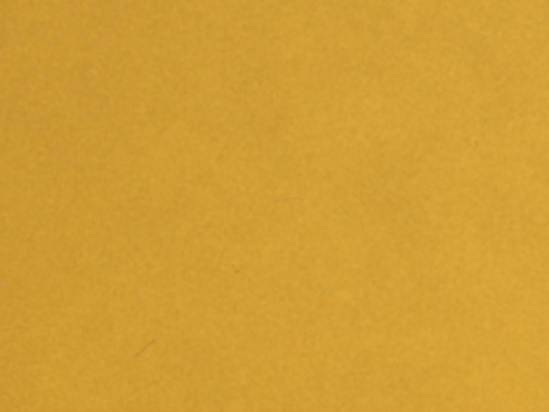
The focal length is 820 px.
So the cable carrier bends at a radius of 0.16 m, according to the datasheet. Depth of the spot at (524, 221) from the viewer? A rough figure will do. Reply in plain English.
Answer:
The z-distance from the camera to the spot at (524, 221) is 0.42 m.
